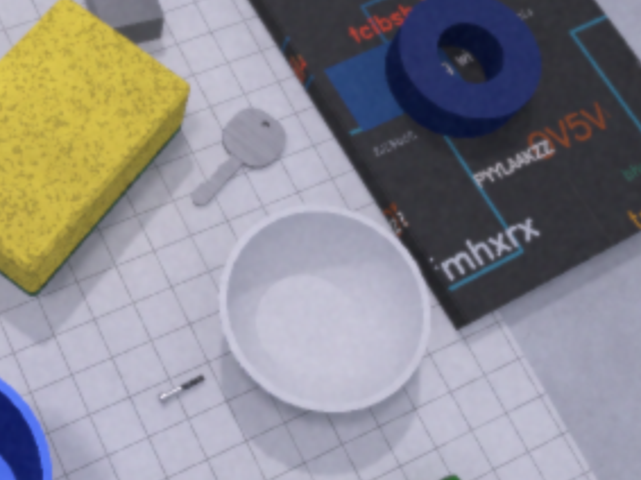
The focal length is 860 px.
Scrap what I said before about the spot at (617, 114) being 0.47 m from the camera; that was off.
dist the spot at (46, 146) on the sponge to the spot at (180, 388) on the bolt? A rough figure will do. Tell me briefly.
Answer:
I'd say 0.11 m.
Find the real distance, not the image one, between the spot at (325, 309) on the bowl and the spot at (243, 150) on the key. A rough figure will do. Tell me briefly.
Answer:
~0.08 m
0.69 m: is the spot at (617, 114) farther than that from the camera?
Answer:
Nope
